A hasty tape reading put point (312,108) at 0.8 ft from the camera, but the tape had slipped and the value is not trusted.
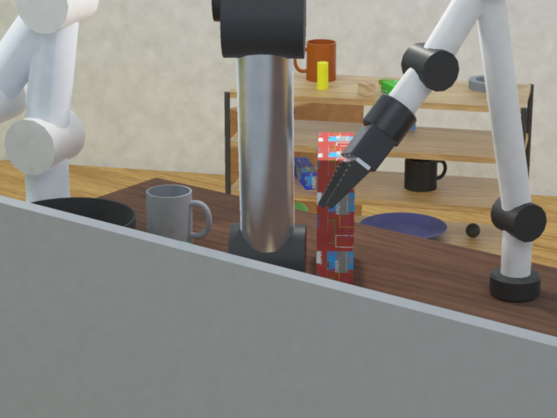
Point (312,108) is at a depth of 14.3 ft.
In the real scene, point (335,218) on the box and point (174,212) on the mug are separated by 1 ft, point to point.
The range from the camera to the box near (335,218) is 7.3 ft.
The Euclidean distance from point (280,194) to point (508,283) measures 1.3 ft.
